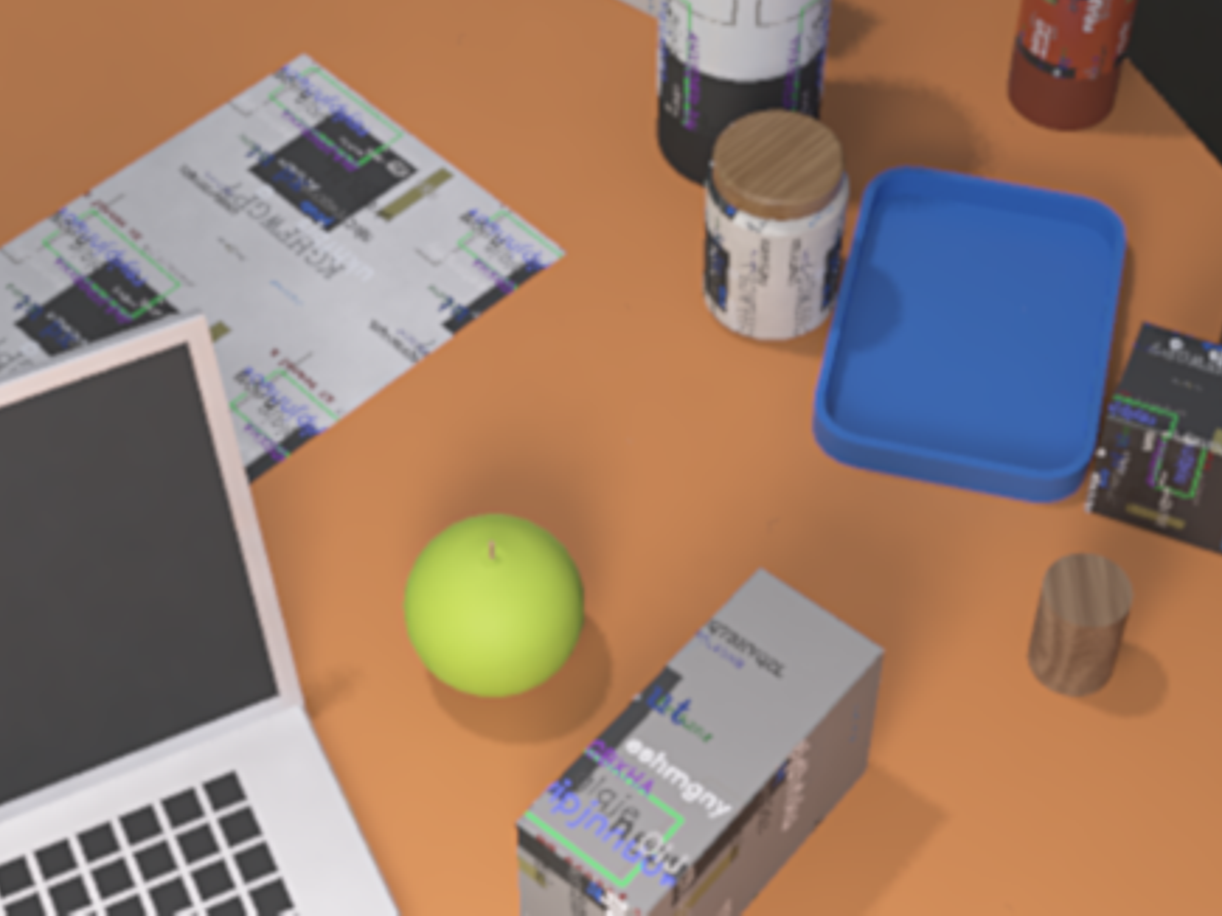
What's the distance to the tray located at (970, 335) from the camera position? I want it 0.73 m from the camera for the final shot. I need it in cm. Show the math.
Real span ≈ 13.6 cm
Endpoints: (837, 306), (1105, 358)
Span in pixels = √((1105 − 837)² + (358 − 306)²) = 273 px
Focal length ≈ 2610 px
Depth = focal length × real span ÷ span in pixels = 2610 × 13.6 ÷ 273 = 130.0 cm
